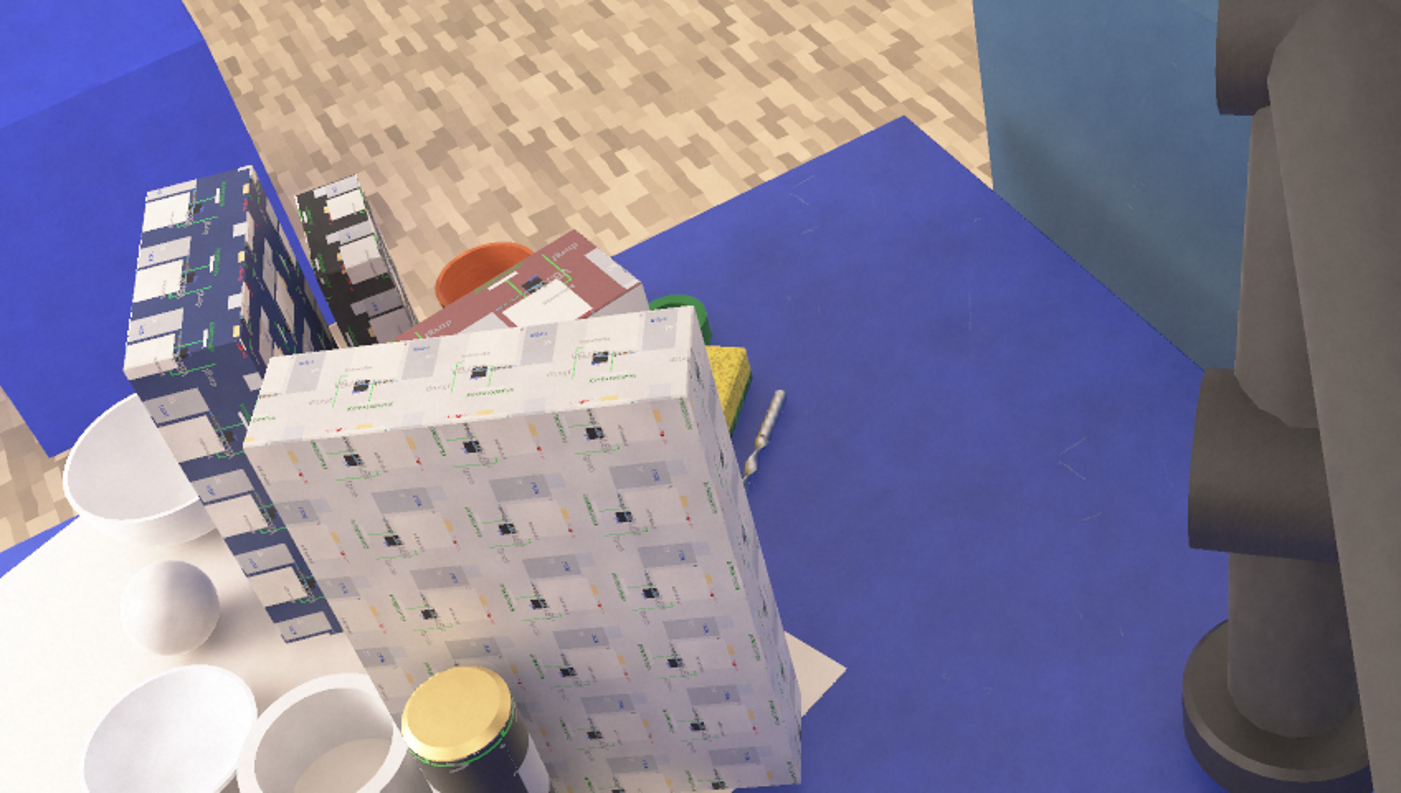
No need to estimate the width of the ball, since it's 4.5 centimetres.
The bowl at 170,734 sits 83.3 centimetres from the camera.
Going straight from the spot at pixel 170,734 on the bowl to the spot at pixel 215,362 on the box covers 20.4 centimetres.
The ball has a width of 4.5 centimetres.
